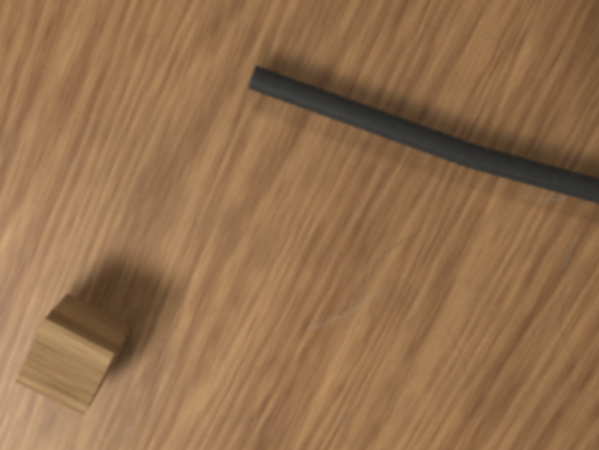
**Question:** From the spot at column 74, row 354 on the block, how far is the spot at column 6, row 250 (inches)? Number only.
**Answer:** 1.6

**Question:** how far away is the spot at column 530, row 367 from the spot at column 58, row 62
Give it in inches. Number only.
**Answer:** 6.2

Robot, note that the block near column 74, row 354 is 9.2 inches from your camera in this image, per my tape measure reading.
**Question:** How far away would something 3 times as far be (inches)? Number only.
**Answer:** 27.6

